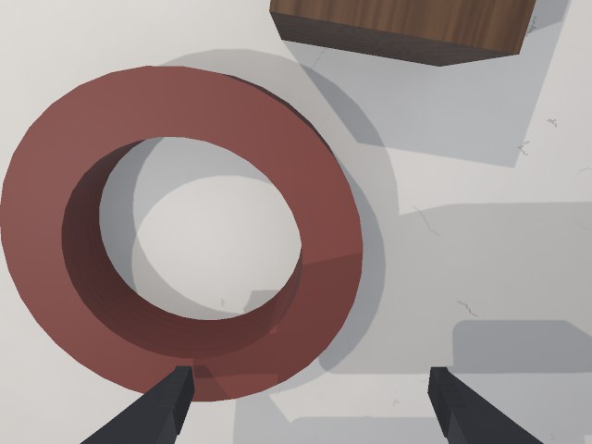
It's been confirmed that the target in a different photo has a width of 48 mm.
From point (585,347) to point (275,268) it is 131 mm.
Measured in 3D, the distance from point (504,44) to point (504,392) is 148 mm.
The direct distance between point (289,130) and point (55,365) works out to 145 mm.
